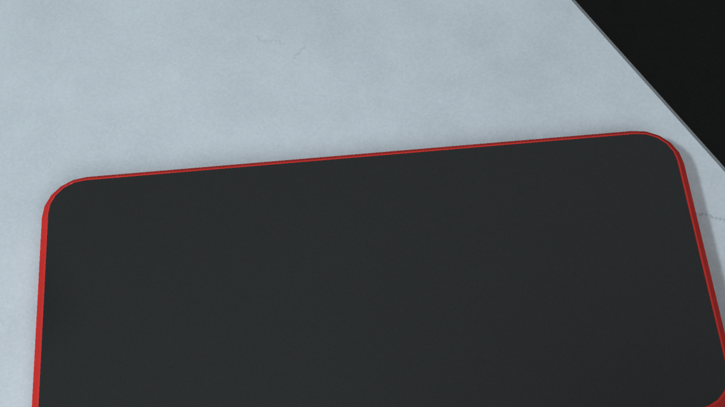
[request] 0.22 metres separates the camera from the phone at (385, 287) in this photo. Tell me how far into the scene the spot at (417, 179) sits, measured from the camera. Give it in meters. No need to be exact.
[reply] 0.23 metres from the camera.
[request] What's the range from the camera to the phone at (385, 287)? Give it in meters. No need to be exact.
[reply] The camera is 0.22 metres from the phone at (385, 287).
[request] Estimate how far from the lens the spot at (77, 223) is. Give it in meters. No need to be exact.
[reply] That's 0.23 metres.
